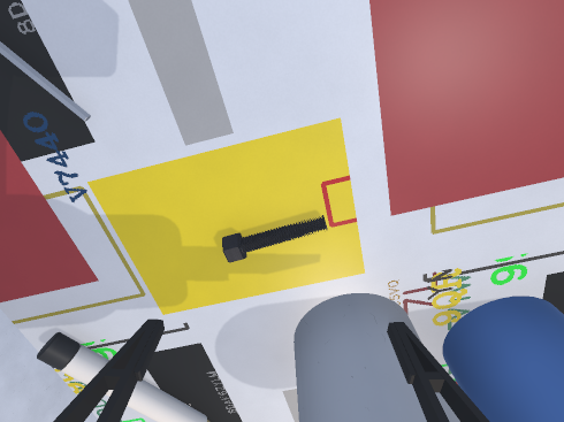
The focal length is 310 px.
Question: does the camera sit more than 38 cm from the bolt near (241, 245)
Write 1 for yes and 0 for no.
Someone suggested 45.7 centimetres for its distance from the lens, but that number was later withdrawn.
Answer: 0

